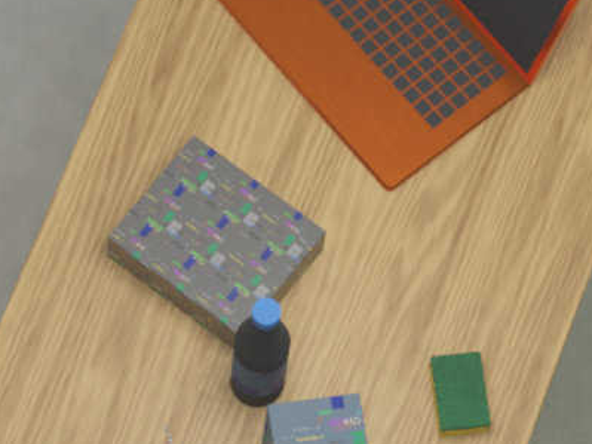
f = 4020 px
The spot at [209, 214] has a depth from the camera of 4.44 metres.
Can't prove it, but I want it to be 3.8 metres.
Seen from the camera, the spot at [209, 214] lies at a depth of 4.44 metres.
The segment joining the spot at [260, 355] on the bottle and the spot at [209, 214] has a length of 0.22 metres.
